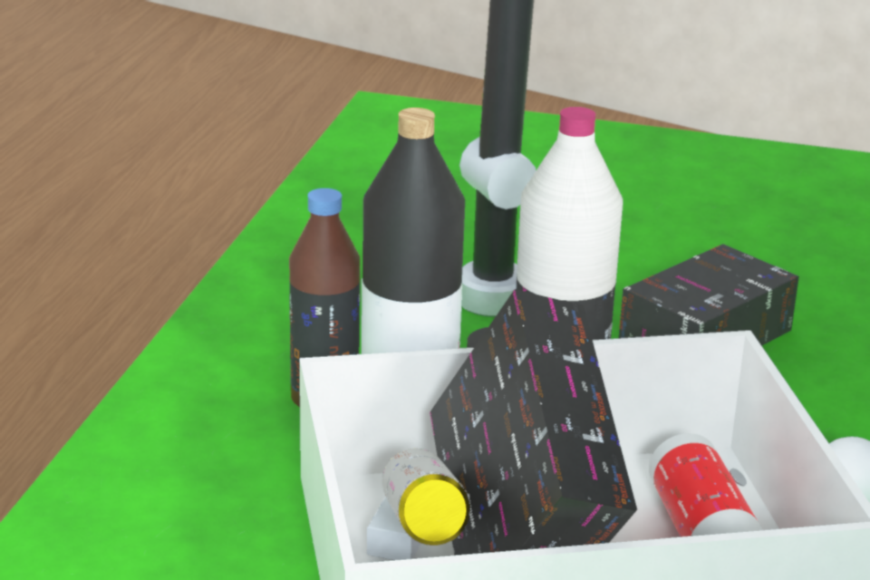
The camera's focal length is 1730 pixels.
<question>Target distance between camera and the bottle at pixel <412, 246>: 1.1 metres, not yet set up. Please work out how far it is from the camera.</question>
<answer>1.46 metres from the camera.</answer>
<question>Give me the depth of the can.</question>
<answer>It's 1.26 metres away.</answer>
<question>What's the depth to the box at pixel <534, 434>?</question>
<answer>Close to 1.28 metres.</answer>
